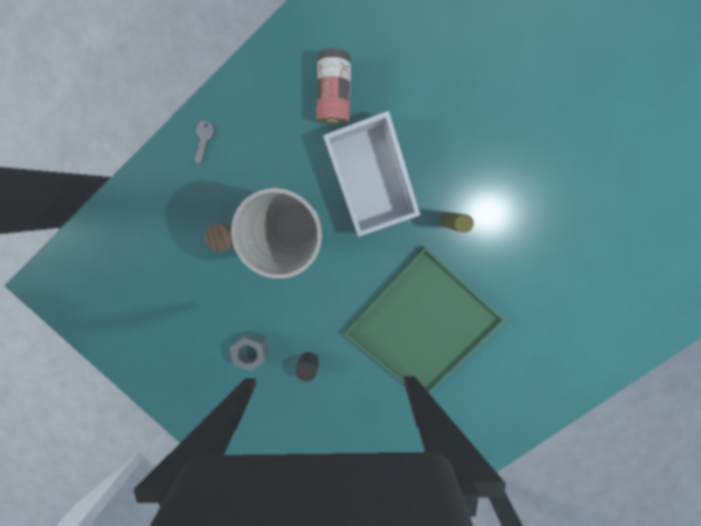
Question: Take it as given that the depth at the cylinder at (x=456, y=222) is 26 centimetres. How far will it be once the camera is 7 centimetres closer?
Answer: 19 centimetres

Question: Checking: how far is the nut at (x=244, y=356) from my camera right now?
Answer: 32.9 centimetres

